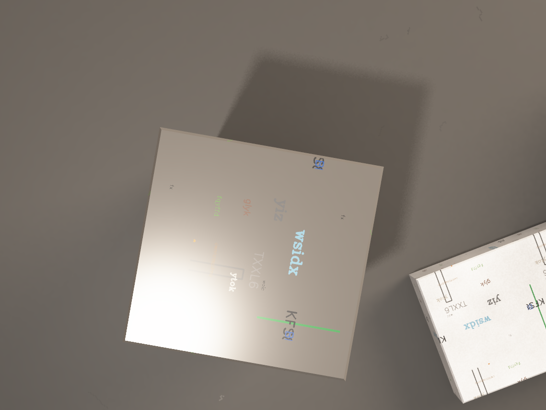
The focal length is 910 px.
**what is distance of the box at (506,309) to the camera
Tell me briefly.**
It's about 0.474 m away.

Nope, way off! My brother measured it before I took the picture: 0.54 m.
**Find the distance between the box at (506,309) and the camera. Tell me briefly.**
0.54 m, as you mentioned.

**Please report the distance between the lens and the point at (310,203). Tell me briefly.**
0.331 m from the camera.

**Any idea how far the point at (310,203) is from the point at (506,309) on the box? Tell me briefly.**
Straight line: 0.252 m.

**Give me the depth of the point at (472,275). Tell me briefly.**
0.54 m from the camera.

